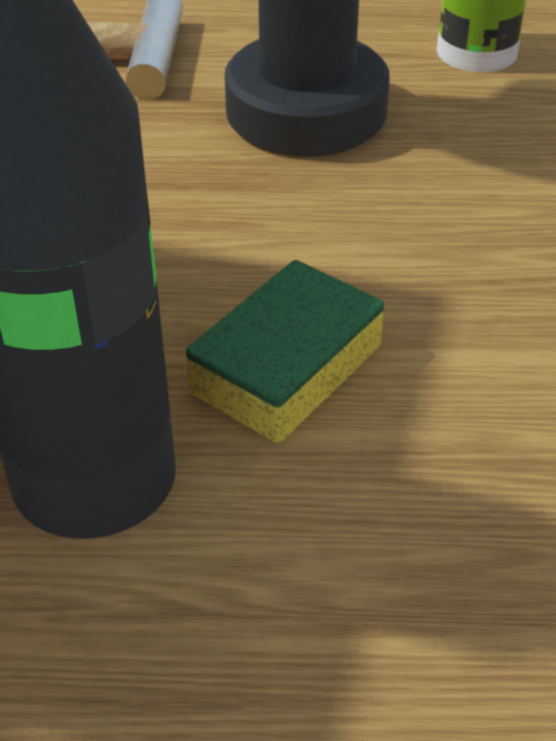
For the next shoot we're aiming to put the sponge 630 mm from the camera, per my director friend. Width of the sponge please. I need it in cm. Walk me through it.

Depth ≈ 53.7 cm
Edge pixels: (242, 301), (331, 393)
Span in pixels = √((331 − 242)² + (393 − 301)²) = 128 px
Focal length ≈ 1090 px
Real span = depth × span in pixels ÷ focal length = 53.7 × 128 ÷ 1090 = 6.3 cm
